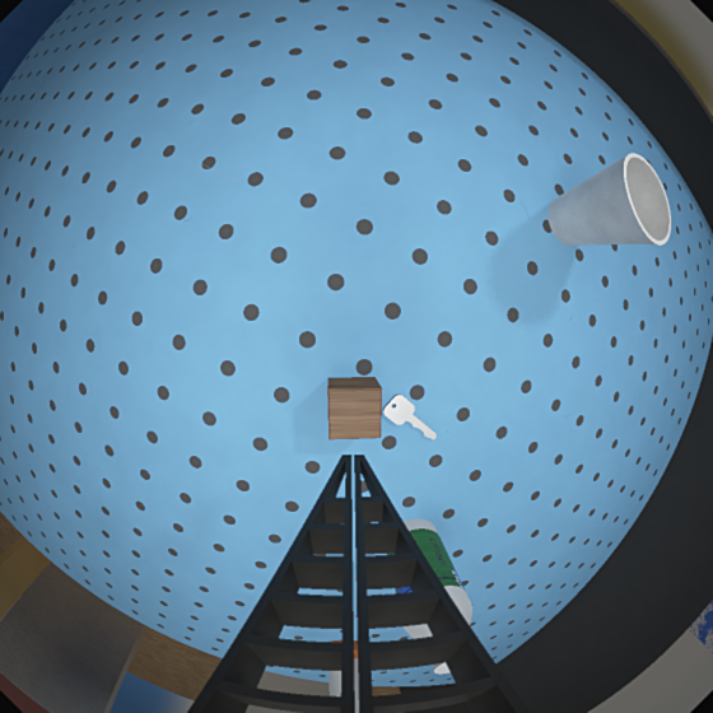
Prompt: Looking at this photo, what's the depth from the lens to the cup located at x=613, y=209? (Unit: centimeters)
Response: 14 cm from the camera.

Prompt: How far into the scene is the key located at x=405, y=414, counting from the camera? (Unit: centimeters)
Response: That's 23.6 cm.

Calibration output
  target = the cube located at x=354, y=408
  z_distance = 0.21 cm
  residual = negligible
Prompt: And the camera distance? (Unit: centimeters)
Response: Roughly 19.8 cm. The 0.21 cm figure must have the wrong number or unit.

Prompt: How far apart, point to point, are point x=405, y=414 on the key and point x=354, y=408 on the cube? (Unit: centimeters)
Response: It's about 5.7 cm.

